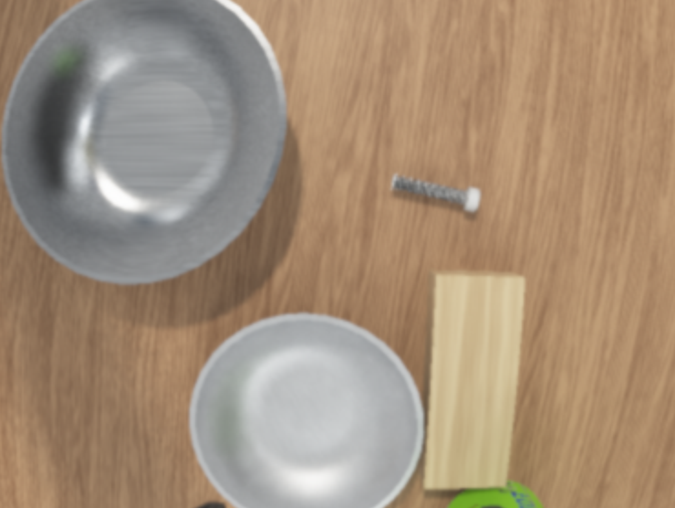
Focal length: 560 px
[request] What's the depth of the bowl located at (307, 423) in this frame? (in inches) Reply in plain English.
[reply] Looks like 11.9 in.
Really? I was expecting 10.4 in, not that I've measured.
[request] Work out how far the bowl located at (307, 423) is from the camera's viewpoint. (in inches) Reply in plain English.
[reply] That's 11.9 in.
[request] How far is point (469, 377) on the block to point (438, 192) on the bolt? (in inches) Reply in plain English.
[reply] Roughly 3.8 in.
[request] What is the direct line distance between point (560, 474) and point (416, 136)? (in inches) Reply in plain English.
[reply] That's roughly 8.6 in.
